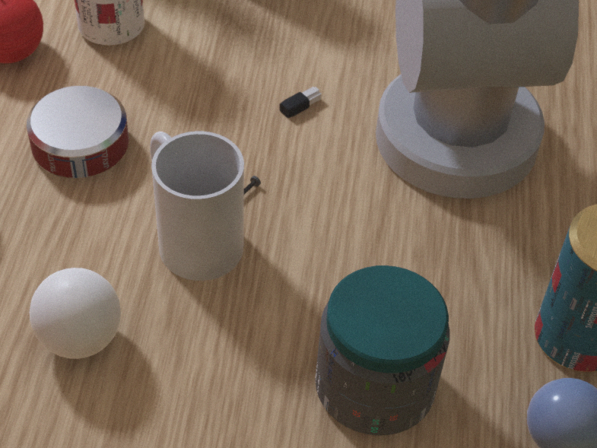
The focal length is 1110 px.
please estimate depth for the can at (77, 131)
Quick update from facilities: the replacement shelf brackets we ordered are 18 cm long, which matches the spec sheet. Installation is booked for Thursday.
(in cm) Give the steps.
Real size ≈ 8.2 cm
Opposite edges: (30, 141), (126, 122)
Size in the image = √((126 - 30)² + (141 - 122)²) = 98 px
Depth = focal length × real size / size in the image = 1110 × 8.2 / 98 = 92.9 cm
